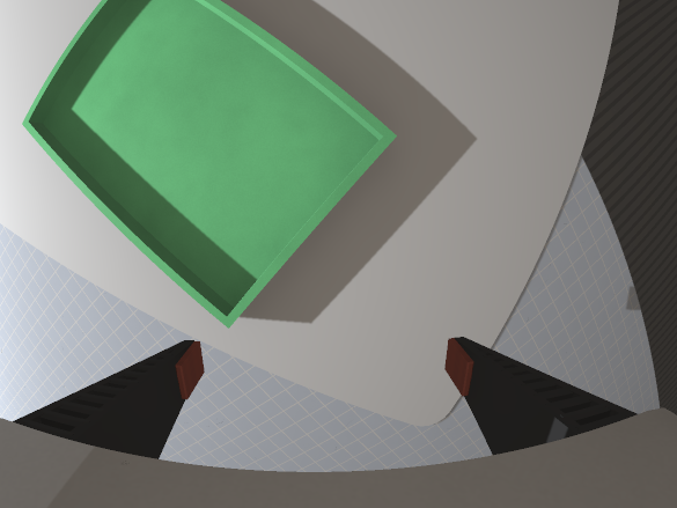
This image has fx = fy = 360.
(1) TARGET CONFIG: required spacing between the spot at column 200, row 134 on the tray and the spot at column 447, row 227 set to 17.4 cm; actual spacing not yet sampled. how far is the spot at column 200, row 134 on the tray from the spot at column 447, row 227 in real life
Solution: 14.3 cm
